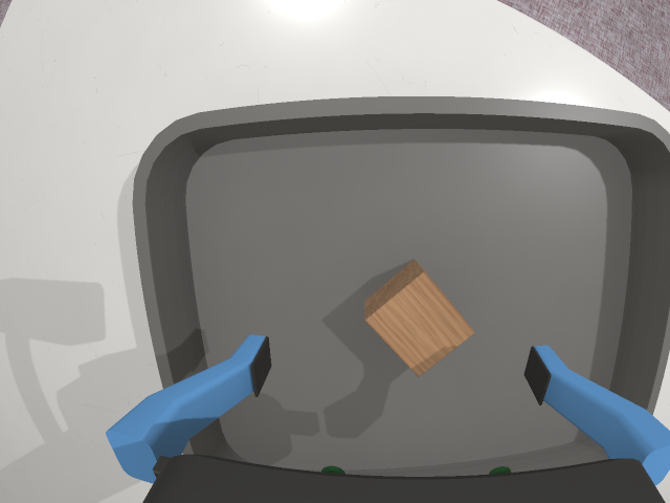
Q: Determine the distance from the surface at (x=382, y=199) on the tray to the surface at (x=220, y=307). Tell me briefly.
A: Roughly 10.5 cm.
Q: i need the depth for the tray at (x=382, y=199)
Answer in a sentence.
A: The camera is 18.8 cm from the tray at (x=382, y=199).
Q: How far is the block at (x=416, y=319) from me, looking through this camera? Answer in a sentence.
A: I'd estimate 16.5 cm.
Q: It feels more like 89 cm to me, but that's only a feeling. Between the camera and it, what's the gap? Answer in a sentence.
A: Its depth is about 16.5 cm.
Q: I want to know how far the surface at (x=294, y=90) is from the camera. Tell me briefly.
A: About 18.5 cm.
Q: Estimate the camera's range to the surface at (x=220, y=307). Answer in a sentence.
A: It's about 20.5 cm away.
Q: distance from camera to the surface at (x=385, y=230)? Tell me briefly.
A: 19.1 cm or so.
